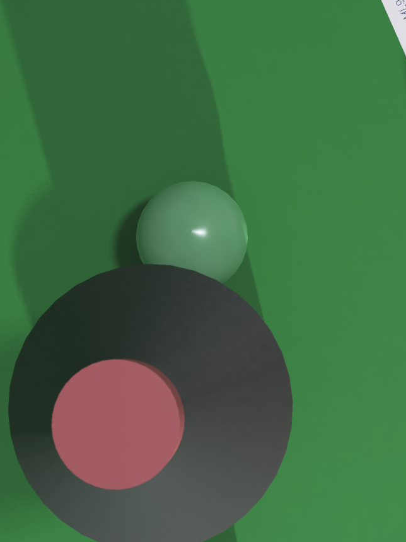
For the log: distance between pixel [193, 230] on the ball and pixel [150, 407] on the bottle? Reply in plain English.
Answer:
As the crow flies, pixel [193, 230] on the ball to pixel [150, 407] on the bottle is 10.4 inches.
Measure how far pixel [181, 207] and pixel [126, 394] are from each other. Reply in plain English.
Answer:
In the real scene, pixel [181, 207] and pixel [126, 394] are separated by 10.6 inches, point to point.
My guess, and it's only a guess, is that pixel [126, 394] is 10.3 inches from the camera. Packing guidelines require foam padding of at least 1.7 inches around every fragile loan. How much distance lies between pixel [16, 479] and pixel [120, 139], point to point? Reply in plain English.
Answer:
Between pixel [16, 479] and pixel [120, 139], the distance is 7.5 inches.
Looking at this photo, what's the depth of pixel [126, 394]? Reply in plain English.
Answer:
Pixel [126, 394] is at a depth of 9.6 inches.
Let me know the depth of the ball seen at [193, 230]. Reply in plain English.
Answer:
Relative to the camera, the ball seen at [193, 230] sits at a depth of 19.7 inches.
